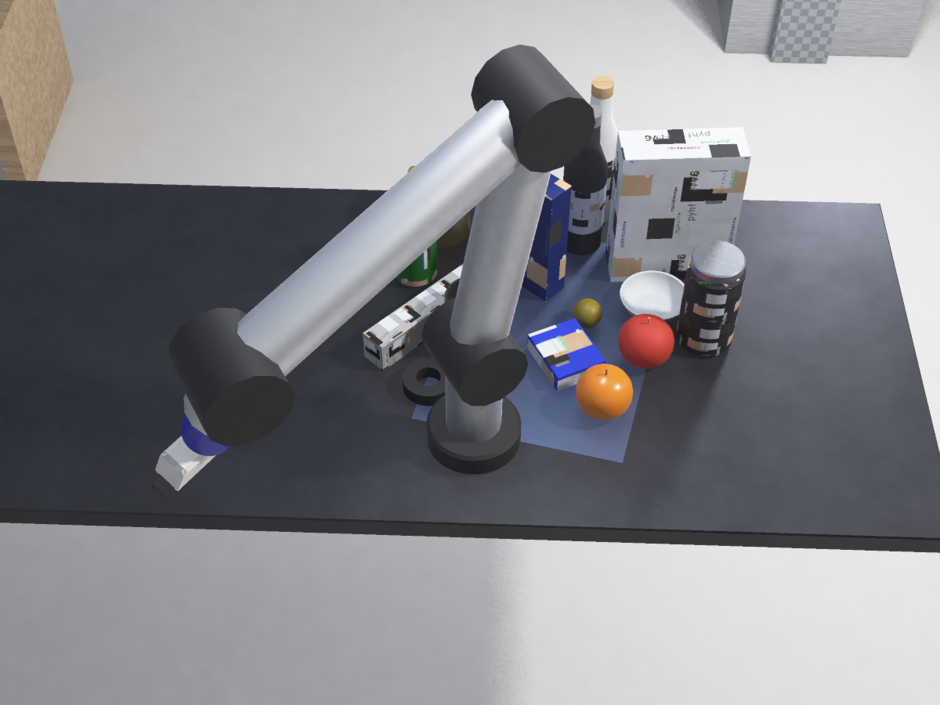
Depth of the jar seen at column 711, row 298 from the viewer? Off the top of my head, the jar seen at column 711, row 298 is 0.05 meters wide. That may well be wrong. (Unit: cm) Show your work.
Physical size ≈ 7.1 cm
Edge pixels: (683, 292), (738, 303)
Apparent size = √((738 − 683)² + (303 − 292)²) = 56 px
Focal length ≈ 1410 px
Distance = focal length × physical size / apparent size = 1410 × 7.1 / 56 = 178.8 cm
